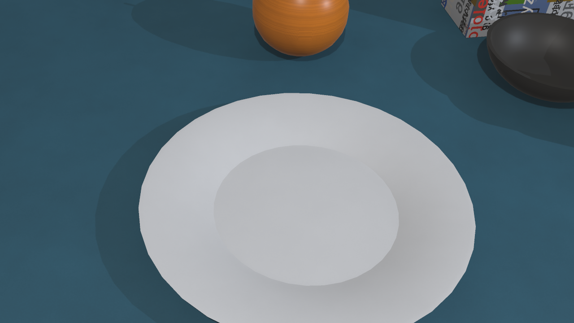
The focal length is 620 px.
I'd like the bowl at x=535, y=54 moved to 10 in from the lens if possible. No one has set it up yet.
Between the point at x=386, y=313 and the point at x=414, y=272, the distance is 1.3 in.
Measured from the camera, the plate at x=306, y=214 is 14.7 in away.
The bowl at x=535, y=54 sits 20.1 in from the camera.
